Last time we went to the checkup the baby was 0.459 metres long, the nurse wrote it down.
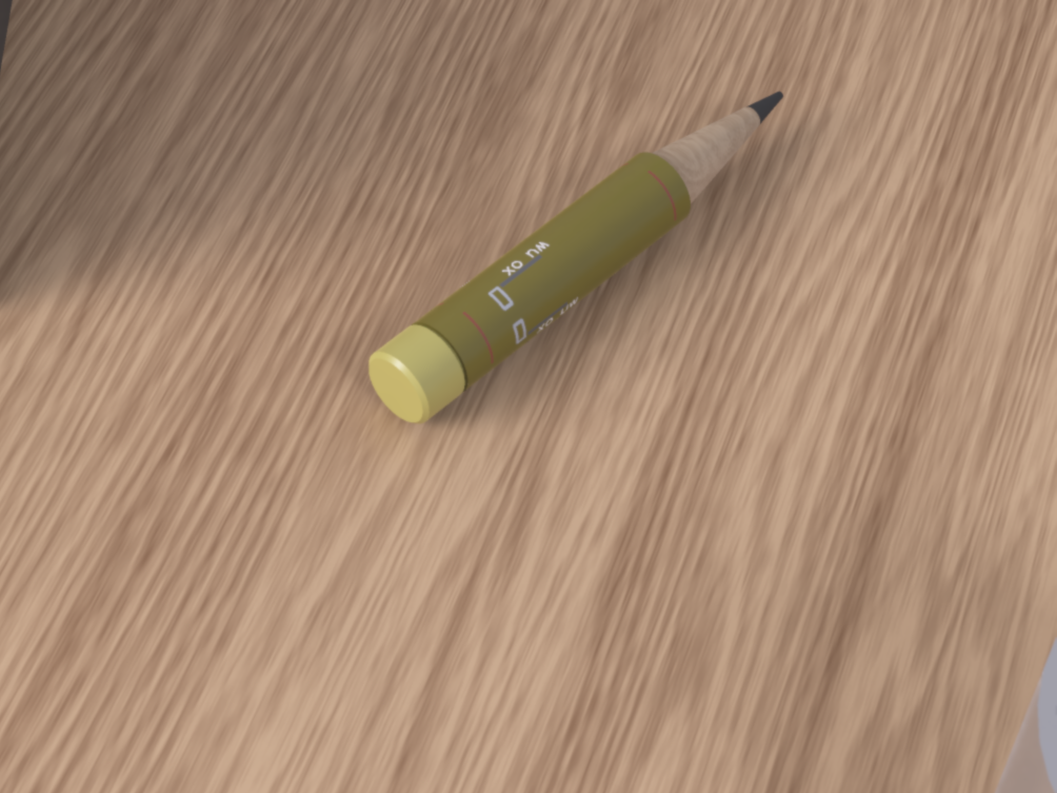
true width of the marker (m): 0.018
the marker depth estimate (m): 0.556
